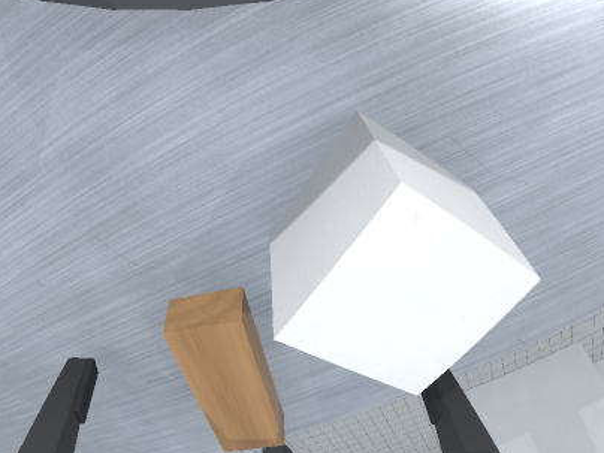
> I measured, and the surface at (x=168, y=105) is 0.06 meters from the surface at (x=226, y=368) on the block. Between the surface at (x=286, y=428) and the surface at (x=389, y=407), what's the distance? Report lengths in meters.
1.22 meters
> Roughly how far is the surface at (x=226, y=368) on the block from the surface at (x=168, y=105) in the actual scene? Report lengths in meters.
0.06 meters
